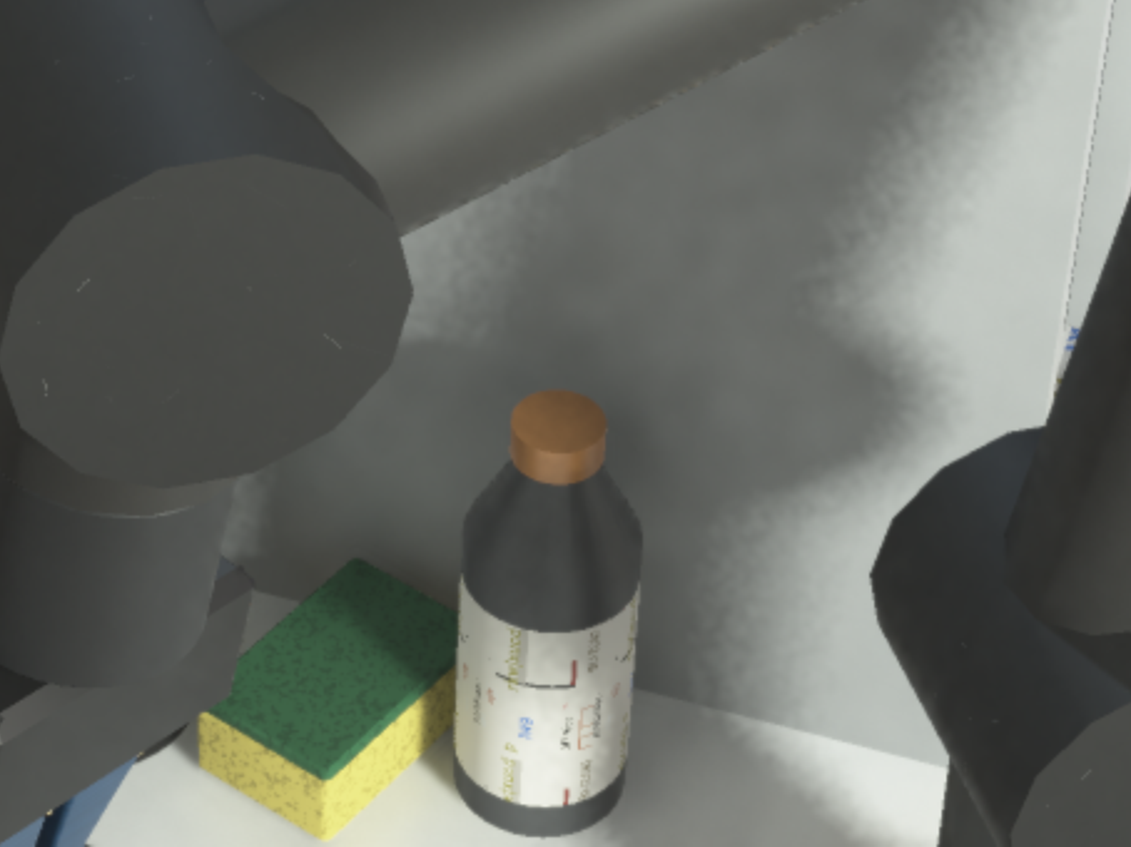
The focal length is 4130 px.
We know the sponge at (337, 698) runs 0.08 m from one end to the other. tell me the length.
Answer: 0.08 m
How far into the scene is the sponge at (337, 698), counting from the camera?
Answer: about 1.17 m
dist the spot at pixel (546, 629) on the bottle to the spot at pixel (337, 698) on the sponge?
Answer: about 0.08 m
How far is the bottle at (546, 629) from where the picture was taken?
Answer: about 1.12 m
